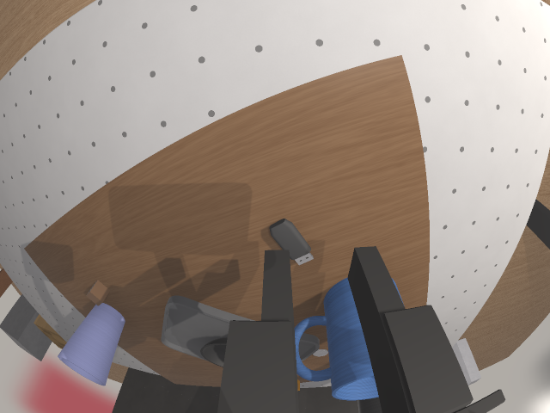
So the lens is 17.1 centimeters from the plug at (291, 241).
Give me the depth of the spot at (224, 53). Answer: 11.7 centimeters
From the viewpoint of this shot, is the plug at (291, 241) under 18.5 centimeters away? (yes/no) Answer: Yes
